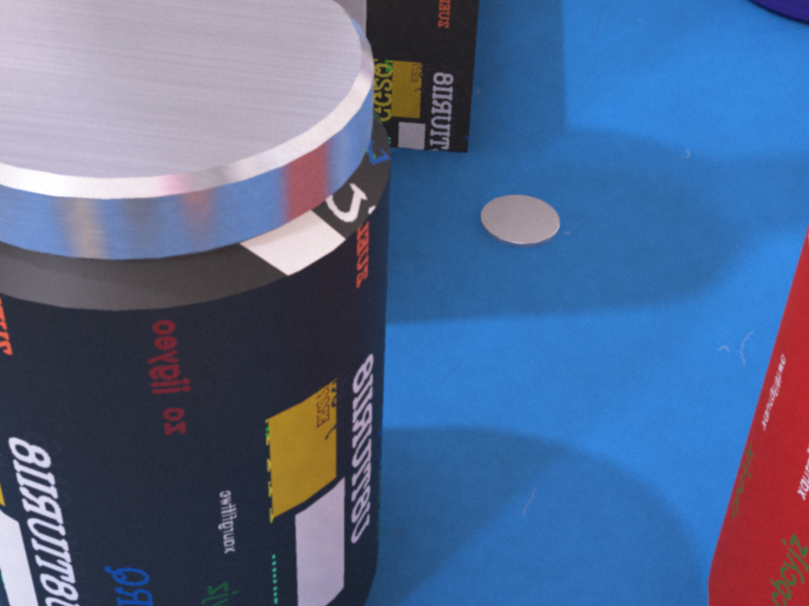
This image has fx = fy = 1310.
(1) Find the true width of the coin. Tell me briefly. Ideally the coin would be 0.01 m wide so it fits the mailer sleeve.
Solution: Close to 0.024 m.
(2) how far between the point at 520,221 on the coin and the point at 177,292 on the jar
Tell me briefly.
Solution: Around 0.213 m, point to point.
